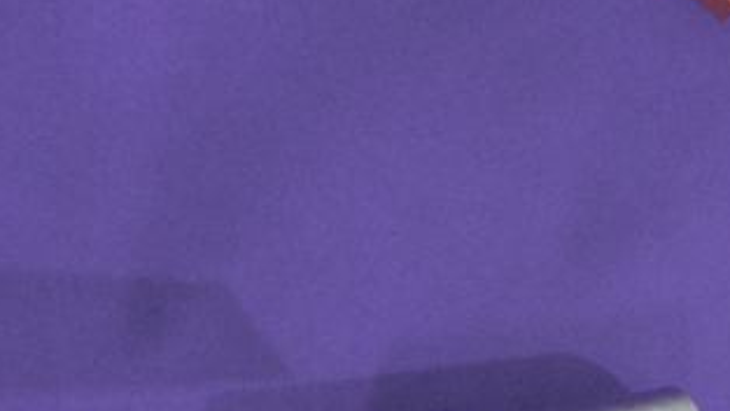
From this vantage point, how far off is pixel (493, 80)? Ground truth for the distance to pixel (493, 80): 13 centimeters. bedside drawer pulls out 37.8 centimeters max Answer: 13 centimeters
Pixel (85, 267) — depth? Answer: 10.9 centimeters
